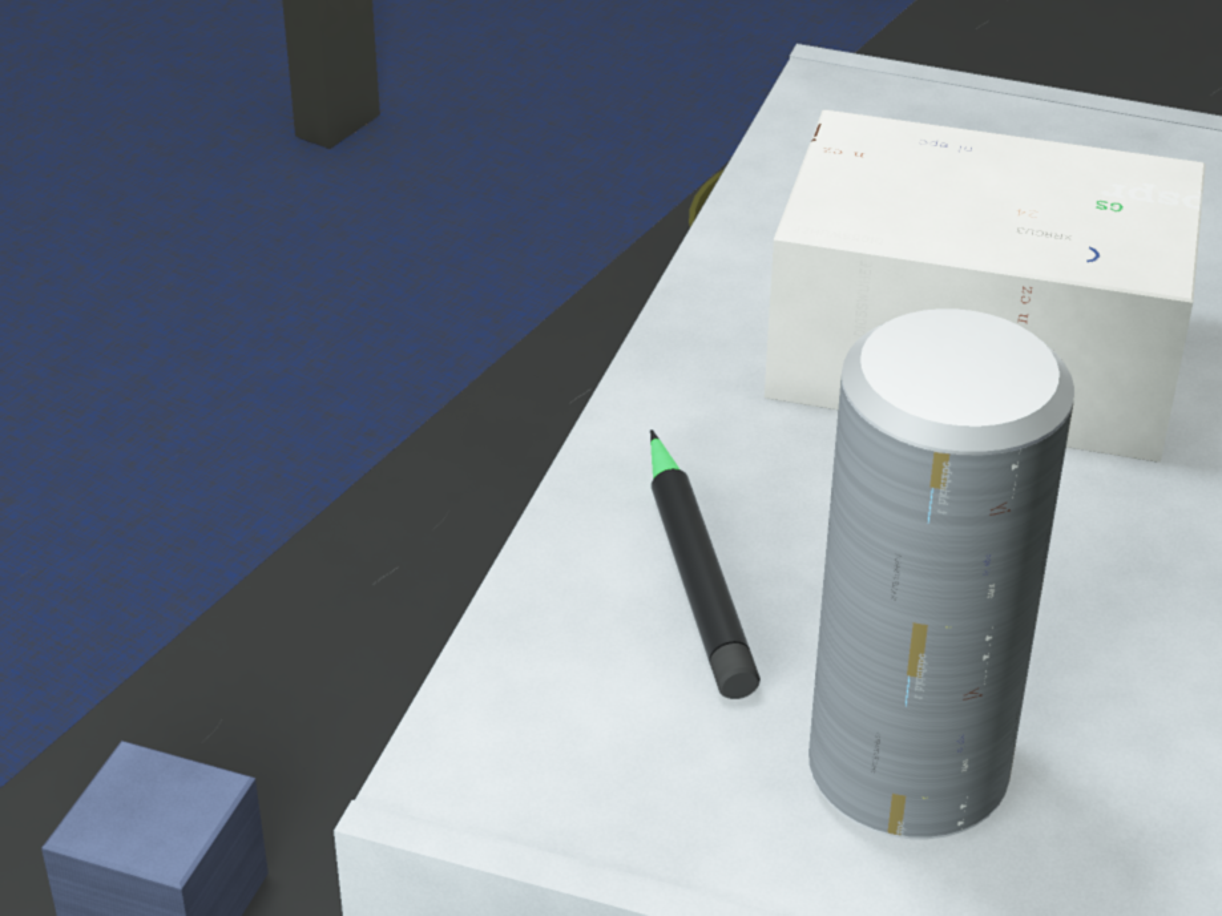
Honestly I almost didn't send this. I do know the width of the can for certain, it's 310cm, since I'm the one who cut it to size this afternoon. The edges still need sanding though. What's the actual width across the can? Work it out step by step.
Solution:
310cm can't be right, so I'll go by the picture.
Distance ≈ 51.6 cm
Opposite edges: (825, 556), (1041, 591)
Size in the image = √((1041 - 825)² + (591 - 556)²) = 219 px
Focal length ≈ 2170 px
Real size = distance × size in the image / focal length = 51.6 × 219 / 2170 = 5.2 cm
